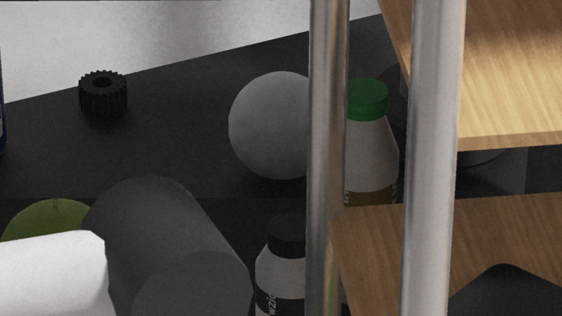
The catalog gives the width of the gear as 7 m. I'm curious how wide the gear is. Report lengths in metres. Roughly 0.03 m. The 7 m figure must have the wrong number or unit.
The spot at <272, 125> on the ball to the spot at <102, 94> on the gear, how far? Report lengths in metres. 0.16 m
